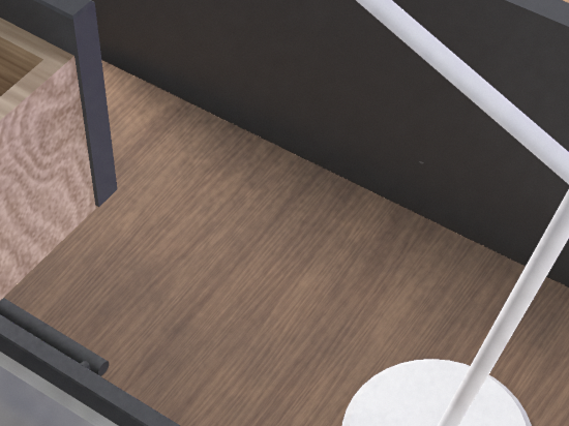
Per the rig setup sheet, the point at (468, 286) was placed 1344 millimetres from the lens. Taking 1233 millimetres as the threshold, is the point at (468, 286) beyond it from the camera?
yep
